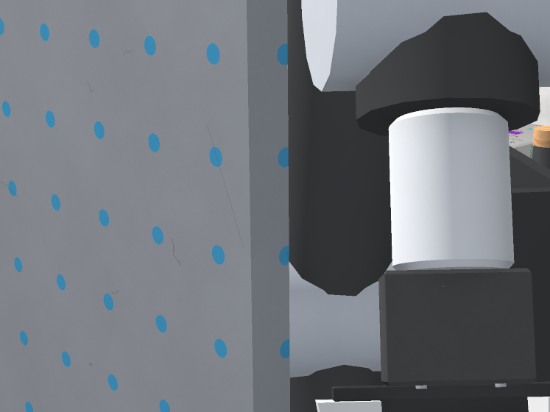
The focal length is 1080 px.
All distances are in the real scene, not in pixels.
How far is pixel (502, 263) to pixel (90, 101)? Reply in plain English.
Measured in 3D, the distance from pixel (502, 263) to pixel (90, 101) is 19.1 cm.
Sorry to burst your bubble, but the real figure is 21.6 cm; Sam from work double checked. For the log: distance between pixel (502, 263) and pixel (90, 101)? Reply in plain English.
From pixel (502, 263) to pixel (90, 101) it is 21.6 cm.
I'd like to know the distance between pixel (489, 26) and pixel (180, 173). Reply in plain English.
In the real scene, pixel (489, 26) and pixel (180, 173) are separated by 16 cm, point to point.
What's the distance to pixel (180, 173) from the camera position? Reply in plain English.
The camera sees pixel (180, 173) at a depth of 49.1 cm.
